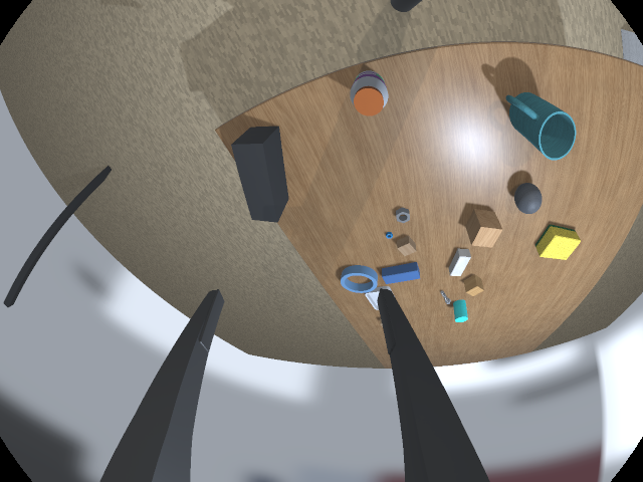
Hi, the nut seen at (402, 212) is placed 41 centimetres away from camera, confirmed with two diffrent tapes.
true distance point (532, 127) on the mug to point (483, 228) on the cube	20.5 centimetres
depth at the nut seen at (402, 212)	41 centimetres
